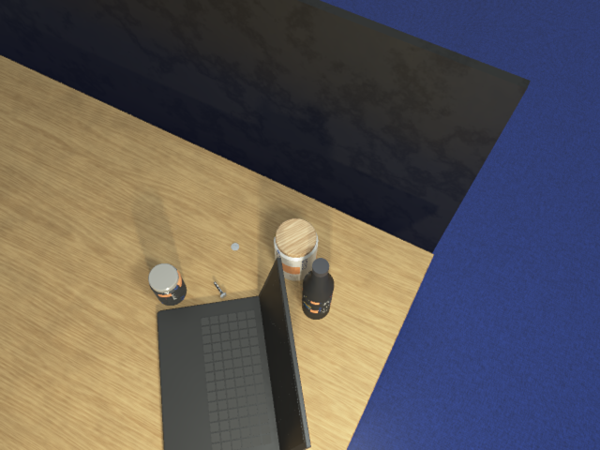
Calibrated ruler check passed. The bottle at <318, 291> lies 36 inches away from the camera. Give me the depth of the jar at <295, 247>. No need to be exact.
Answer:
38 inches
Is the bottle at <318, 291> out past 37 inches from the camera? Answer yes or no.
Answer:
no
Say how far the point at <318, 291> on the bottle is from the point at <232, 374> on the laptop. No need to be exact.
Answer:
9 inches
